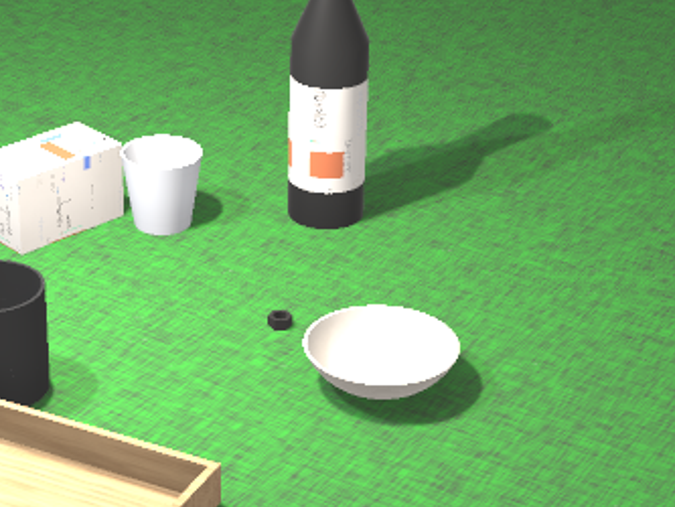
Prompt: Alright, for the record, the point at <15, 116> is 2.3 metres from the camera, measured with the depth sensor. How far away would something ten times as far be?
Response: 23 metres

